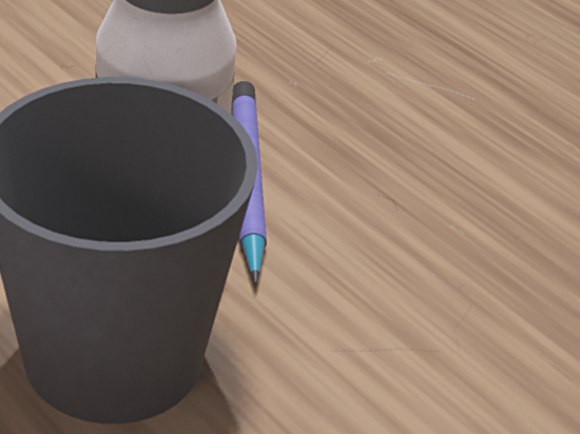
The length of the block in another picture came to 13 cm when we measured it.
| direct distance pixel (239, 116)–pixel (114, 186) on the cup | 10 cm |
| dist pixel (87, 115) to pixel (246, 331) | 8.5 cm |
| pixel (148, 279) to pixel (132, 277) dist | 0.4 cm |
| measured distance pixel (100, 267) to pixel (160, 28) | 8.7 cm |
